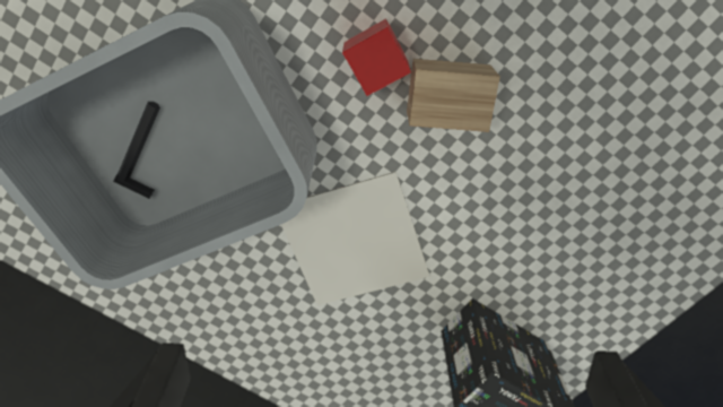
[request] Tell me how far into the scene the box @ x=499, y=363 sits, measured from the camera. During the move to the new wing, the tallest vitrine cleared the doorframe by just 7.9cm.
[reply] Estimated at 42.8cm.
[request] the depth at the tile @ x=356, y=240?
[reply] The depth is 46.3cm.
